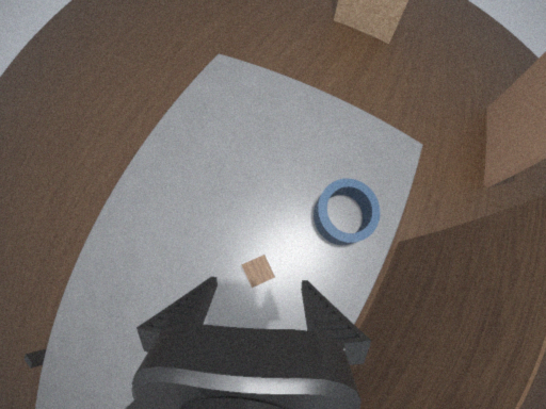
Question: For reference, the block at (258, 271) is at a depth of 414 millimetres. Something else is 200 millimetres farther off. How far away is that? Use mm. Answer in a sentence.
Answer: Going by the figure you gave, it's 614 millimetres.

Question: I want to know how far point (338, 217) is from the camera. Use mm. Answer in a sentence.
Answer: It's 484 millimetres away.

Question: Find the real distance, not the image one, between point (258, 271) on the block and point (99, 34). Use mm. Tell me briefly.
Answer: Straight line: 3065 millimetres.

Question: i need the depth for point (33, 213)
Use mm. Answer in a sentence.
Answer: The depth is 1282 millimetres.

